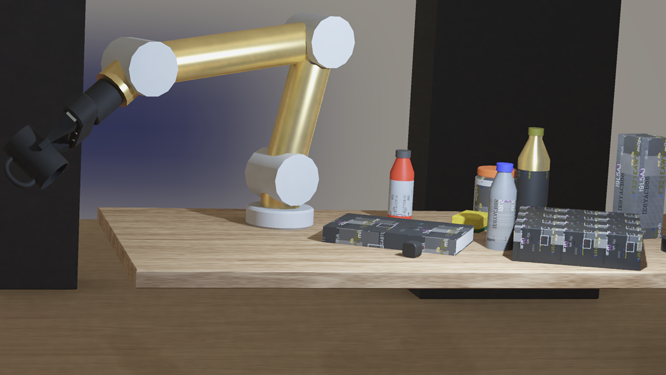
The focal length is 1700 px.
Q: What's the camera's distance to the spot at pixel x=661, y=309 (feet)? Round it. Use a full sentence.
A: The depth at the spot at pixel x=661, y=309 is 20 feet.
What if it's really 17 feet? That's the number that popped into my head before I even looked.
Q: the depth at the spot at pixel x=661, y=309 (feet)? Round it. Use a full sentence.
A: The camera is separated from the spot at pixel x=661, y=309 by 20 feet.
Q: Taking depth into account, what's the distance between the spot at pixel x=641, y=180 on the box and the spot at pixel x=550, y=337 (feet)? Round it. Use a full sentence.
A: A string stretched from the spot at pixel x=641, y=180 on the box to the spot at pixel x=550, y=337 would measure 8 feet.
